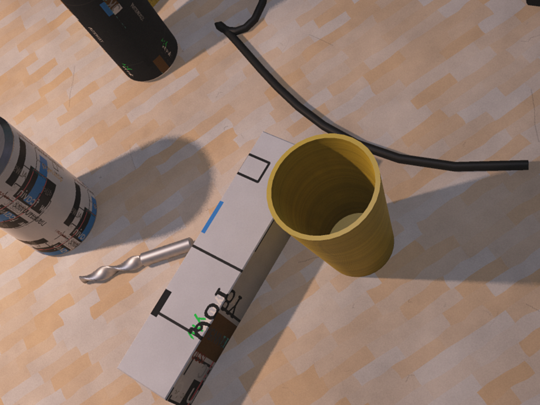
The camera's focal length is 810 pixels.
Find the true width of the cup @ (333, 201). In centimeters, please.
6.8

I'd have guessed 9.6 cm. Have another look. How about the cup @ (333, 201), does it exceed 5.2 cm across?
Yes.

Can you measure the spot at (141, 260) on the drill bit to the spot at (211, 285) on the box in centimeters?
8.4

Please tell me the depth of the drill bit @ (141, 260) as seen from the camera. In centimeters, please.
61.3

